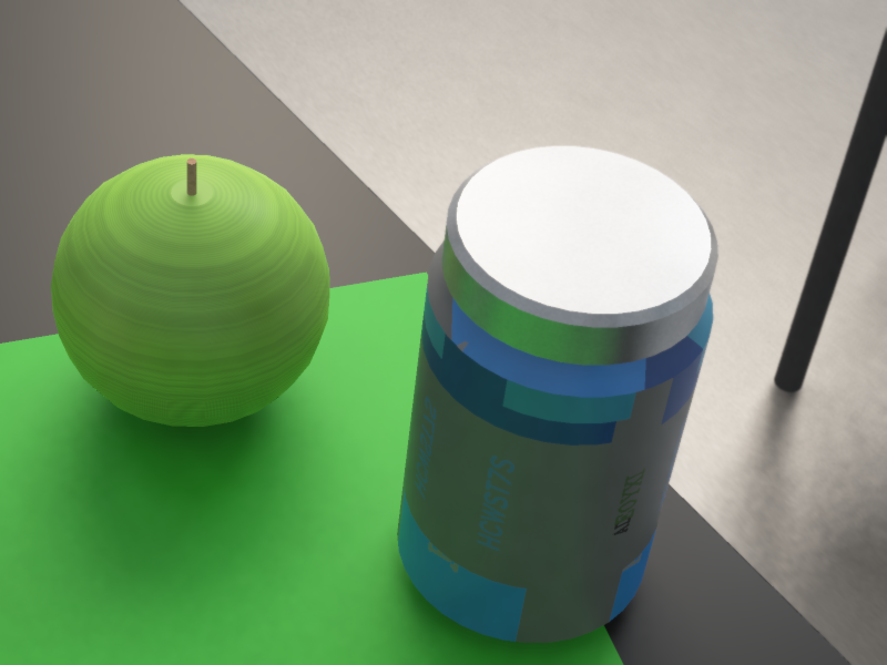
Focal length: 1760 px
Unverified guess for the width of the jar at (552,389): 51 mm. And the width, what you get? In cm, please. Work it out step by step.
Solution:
Distance ≈ 40.0 cm
Edges: (416, 377), (688, 411)
Size in pixels = √((688 − 416)² + (411 − 377)²) = 274 px
Real size = distance × size in pixels ÷ focal length = 40.0 × 274 ÷ 1760 = 6.2 cm
